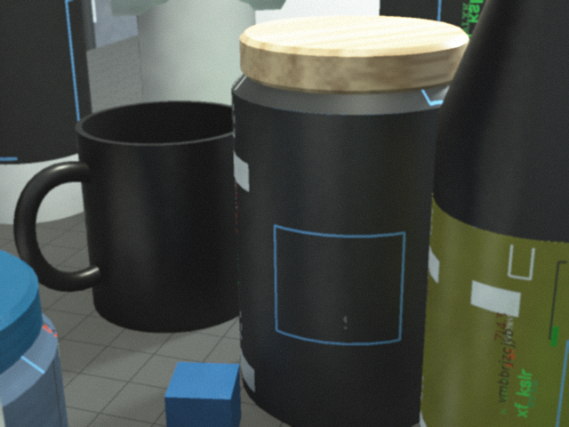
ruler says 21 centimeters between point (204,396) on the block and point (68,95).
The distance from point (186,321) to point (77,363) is 4 centimeters.
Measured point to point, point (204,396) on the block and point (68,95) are 21 centimeters apart.
